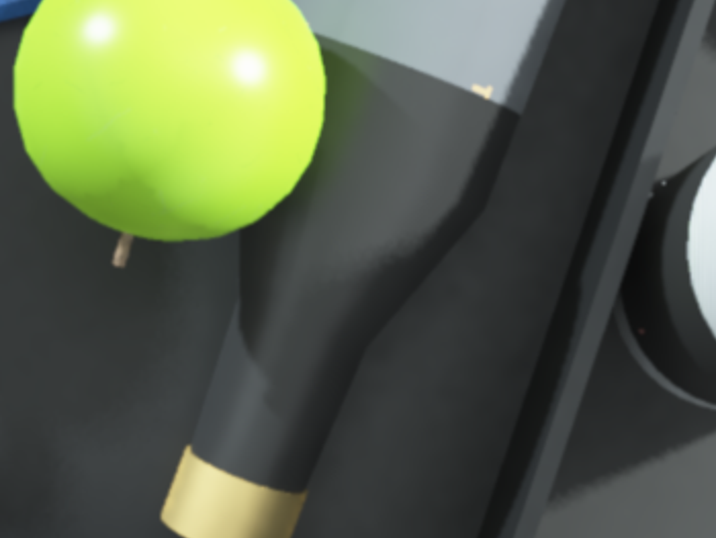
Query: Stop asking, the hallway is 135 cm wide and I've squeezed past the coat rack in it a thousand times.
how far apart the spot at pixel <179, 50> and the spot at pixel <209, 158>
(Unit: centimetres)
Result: The distance is about 2.2 cm.
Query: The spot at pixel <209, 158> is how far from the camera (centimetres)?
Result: Roughly 36.2 cm from the viewpoint.
